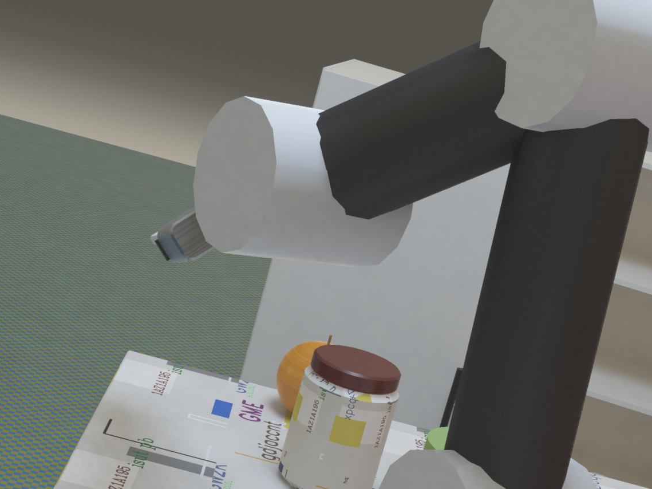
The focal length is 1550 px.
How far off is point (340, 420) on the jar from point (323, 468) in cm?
Estimated: 4.3 centimeters.
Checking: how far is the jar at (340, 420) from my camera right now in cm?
124.9 centimeters from the camera.
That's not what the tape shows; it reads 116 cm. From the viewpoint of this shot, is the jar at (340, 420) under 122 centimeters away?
yes
